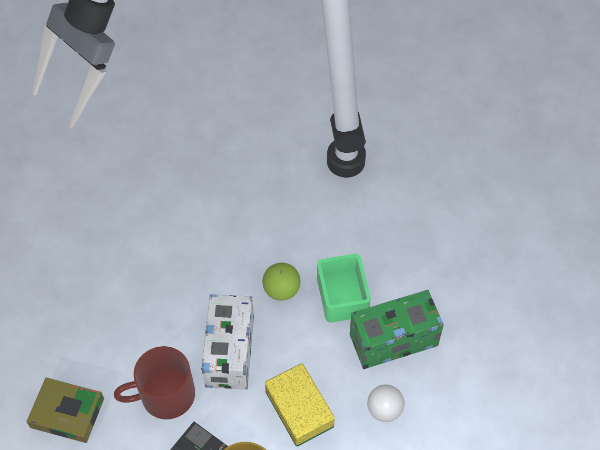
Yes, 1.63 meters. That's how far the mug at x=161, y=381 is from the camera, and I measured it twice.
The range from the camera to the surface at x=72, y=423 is 1.57 meters.
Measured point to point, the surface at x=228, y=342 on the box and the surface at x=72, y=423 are 0.26 meters apart.
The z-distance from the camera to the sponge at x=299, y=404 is 1.57 meters.
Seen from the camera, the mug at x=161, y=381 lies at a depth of 1.63 meters.
